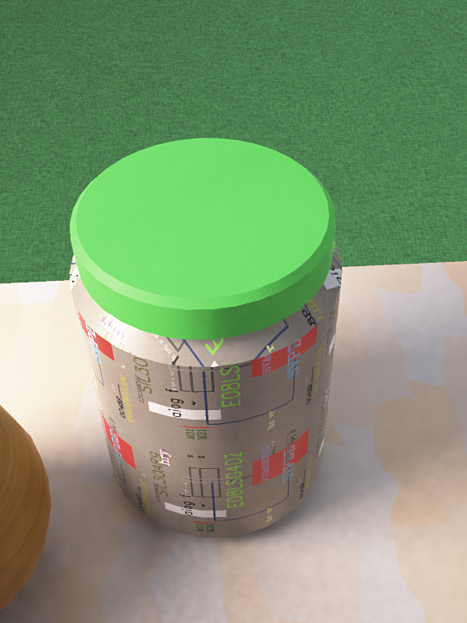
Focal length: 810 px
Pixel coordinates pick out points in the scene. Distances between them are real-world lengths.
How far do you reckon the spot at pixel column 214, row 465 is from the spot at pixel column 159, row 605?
The distance is about 5.8 cm.
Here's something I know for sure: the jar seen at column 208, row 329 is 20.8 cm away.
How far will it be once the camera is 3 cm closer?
Going by the figure you gave, it's 17.8 cm.
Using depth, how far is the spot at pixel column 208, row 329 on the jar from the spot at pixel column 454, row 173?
Straight line: 182.7 cm.
